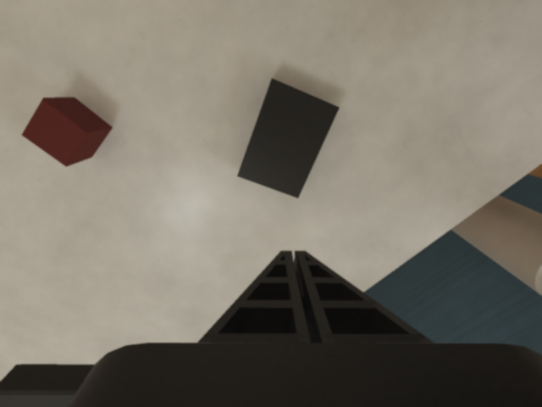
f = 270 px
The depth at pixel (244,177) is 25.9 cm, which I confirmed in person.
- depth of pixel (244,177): 25.9 cm
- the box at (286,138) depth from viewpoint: 24.6 cm
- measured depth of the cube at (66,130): 22.5 cm
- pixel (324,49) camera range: 24.2 cm
